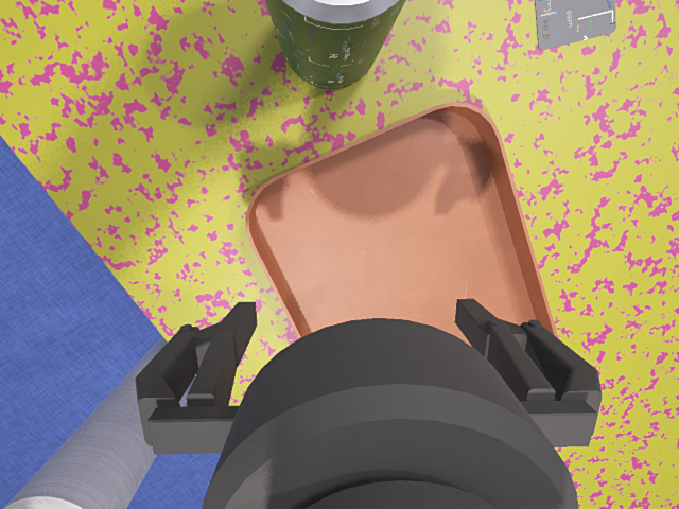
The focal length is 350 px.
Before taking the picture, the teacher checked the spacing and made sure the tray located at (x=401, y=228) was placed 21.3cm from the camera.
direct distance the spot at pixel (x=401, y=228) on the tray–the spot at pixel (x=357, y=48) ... 11cm.
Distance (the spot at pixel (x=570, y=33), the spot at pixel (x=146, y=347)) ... 115cm.
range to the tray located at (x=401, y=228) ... 21.3cm.
